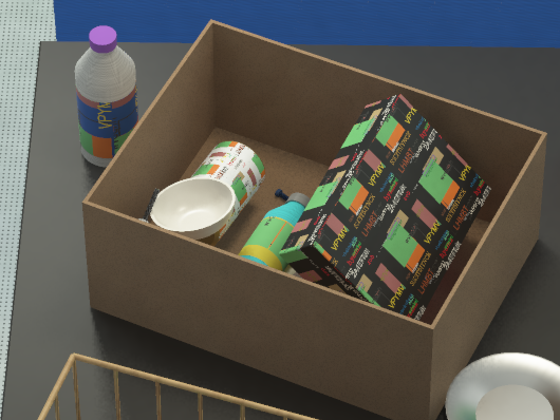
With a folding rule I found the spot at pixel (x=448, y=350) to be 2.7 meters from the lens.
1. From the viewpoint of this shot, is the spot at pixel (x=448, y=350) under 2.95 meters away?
yes
